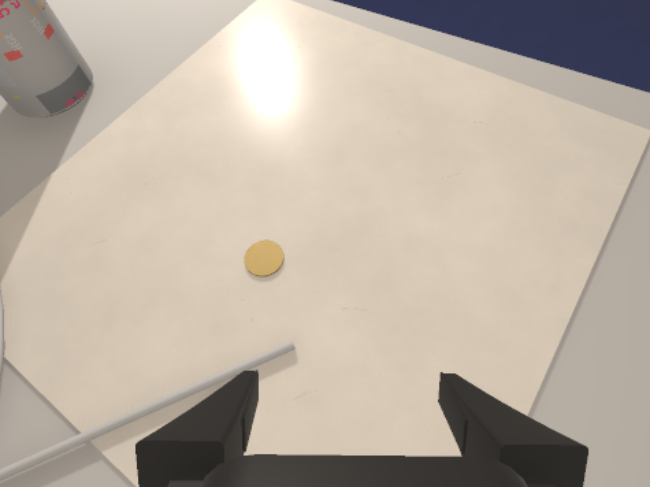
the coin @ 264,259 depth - 25.5 cm
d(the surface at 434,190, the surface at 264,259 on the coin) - 11.5 cm
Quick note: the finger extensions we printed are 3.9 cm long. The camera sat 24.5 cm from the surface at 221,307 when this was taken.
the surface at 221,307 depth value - 24.5 cm
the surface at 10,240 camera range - 27.6 cm
